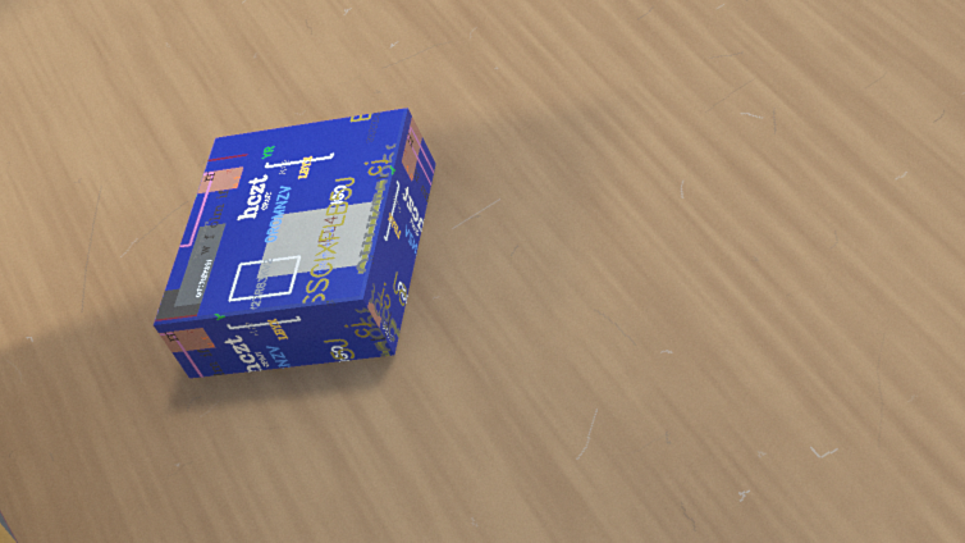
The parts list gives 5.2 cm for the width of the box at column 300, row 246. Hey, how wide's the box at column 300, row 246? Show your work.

Real span ≈ 5.2 cm (as stated)
There's nothing to calculate: the width is 5.2 cm.
